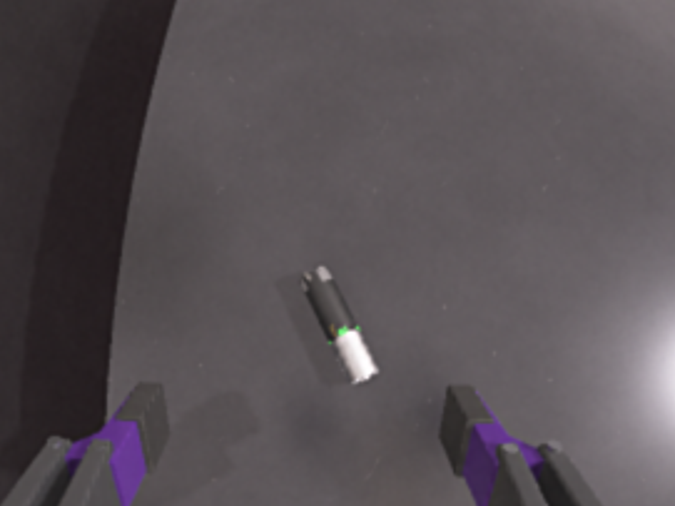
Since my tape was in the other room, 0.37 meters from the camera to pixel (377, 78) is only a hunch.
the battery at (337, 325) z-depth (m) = 0.246
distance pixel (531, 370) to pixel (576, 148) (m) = 0.145
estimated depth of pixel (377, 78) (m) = 0.31
